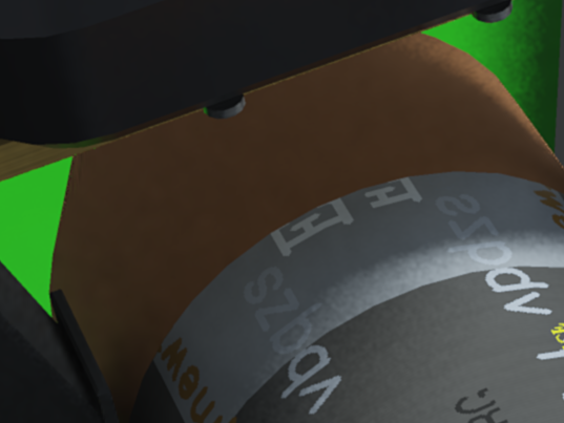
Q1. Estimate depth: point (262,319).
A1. 361 mm

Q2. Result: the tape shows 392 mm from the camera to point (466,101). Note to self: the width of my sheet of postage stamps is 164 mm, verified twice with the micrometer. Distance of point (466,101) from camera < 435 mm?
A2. Yes

